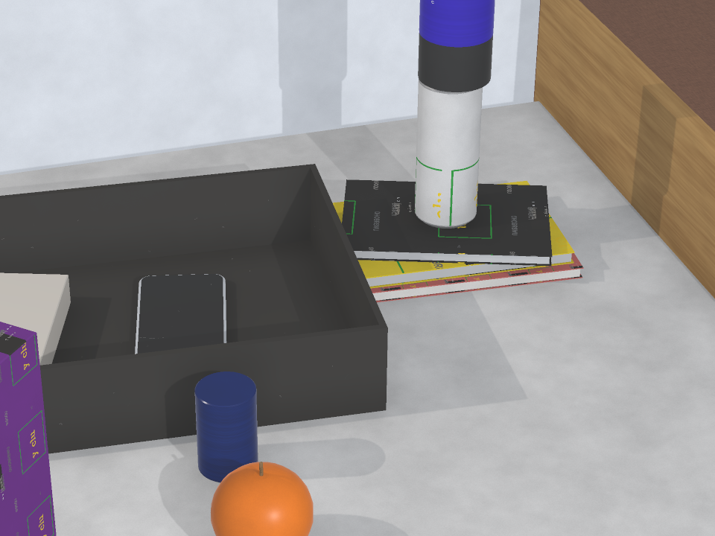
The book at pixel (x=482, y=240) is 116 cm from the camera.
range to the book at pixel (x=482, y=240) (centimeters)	116
